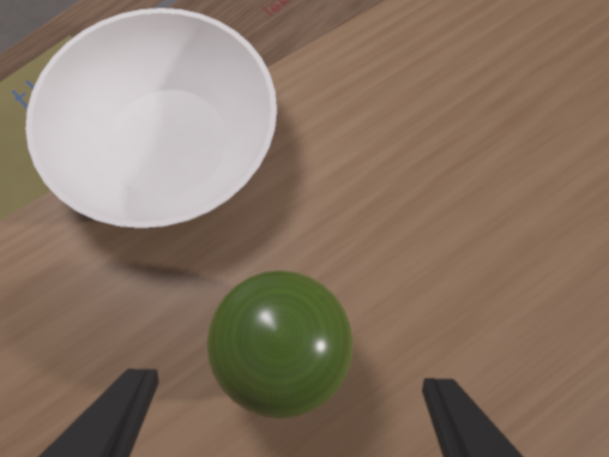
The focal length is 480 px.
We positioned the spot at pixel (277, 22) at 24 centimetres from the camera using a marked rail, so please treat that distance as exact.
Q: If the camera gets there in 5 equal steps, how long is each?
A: It works out to 4.8 centimetres.
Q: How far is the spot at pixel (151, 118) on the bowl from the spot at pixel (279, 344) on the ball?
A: It comes to 12.9 centimetres.
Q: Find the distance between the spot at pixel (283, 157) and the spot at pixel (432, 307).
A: It comes to 9.1 centimetres.
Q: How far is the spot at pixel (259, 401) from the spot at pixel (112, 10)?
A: It comes to 20.3 centimetres.
